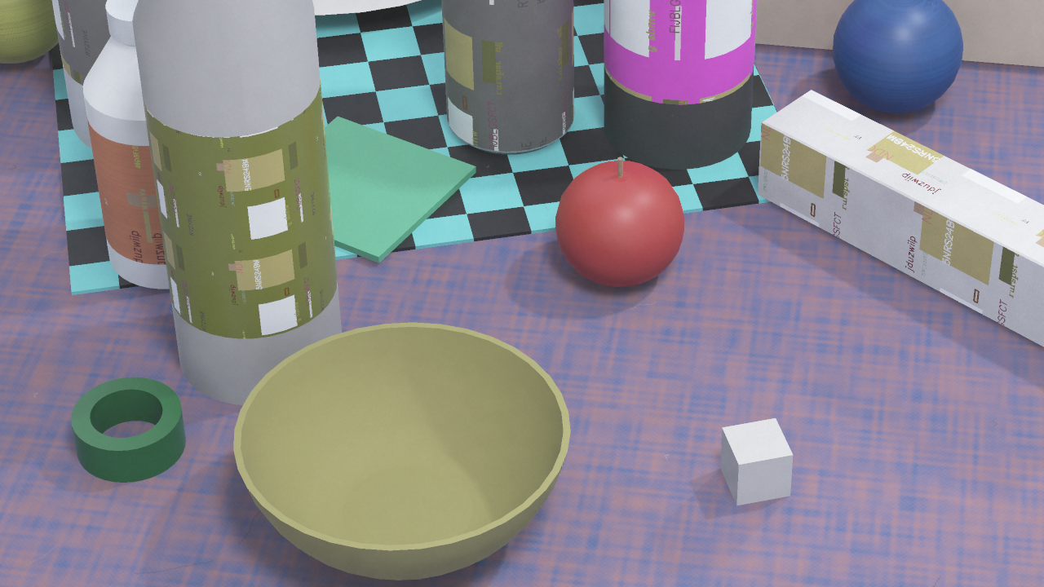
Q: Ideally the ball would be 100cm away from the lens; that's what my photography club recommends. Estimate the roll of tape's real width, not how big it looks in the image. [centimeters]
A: 4.8cm
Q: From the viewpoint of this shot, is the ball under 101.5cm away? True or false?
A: False
